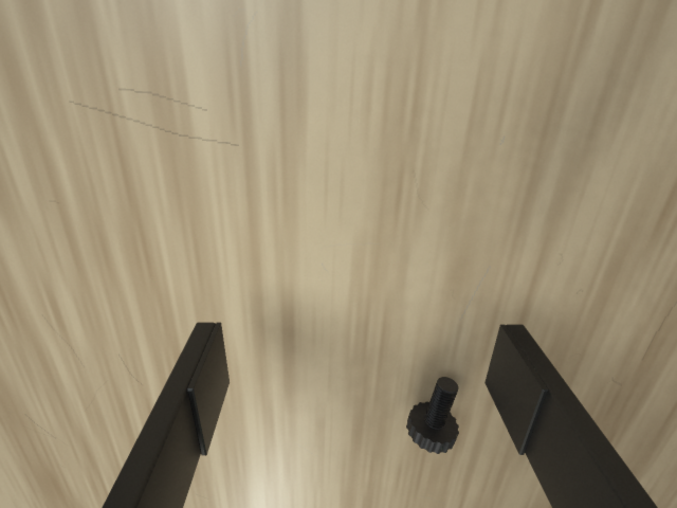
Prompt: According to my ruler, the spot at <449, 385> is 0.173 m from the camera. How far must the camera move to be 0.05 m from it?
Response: 0.123 m

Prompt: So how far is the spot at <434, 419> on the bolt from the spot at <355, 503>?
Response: Roughly 0.102 m

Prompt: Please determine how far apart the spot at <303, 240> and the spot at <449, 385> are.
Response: Roughly 0.093 m

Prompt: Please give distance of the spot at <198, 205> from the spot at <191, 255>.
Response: Roughly 0.024 m

